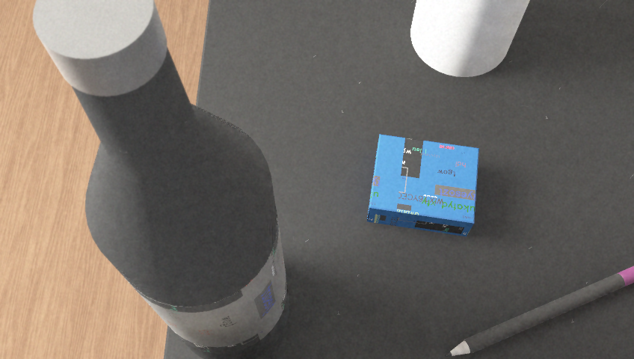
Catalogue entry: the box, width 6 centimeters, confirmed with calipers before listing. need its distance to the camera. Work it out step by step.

Physical span ≈ 6.0 cm (given)
Opposite edges: (373, 178), (475, 192)
Span in pixels = sqrt((475 - 373)^2 + (192 - 178)^2) = 103 px
Focal length ≈ 670 px
Depth = focal length * physical span / span in pixels = 670 * 6.0 / 103 = 39.0 cm
